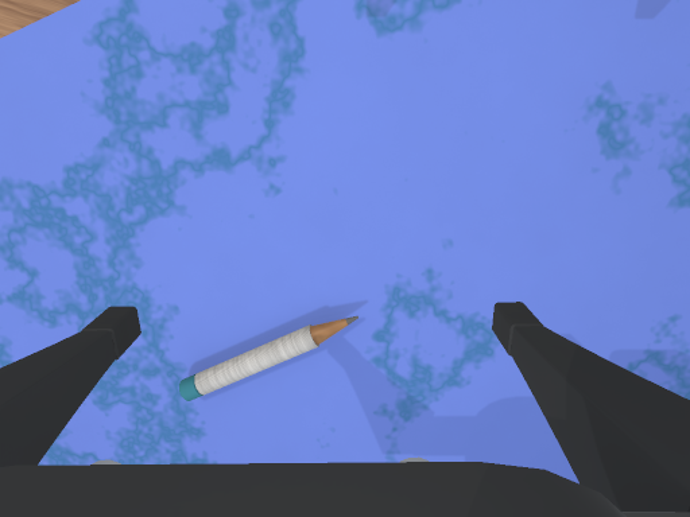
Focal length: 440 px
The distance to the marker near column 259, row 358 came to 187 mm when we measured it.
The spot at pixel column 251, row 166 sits 176 mm from the camera.
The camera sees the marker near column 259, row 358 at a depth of 187 mm.
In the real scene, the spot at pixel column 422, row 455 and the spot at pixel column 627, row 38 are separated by 193 mm, point to point.
